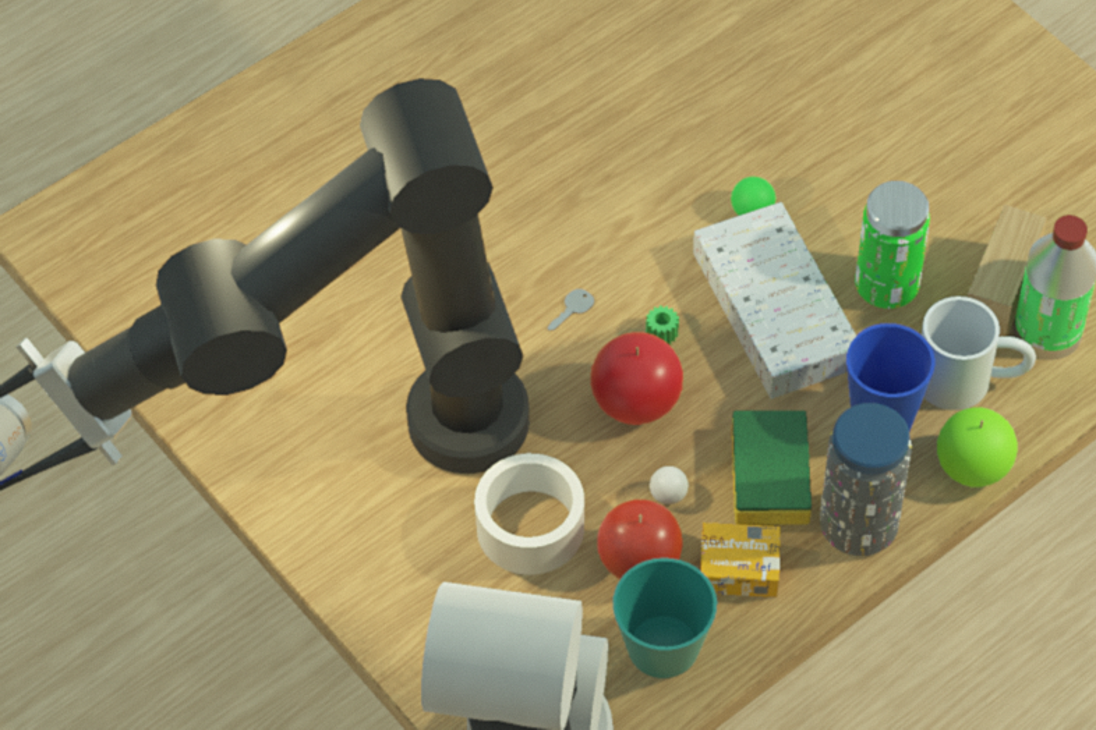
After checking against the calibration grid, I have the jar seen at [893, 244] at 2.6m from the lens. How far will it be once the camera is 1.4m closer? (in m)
1.2
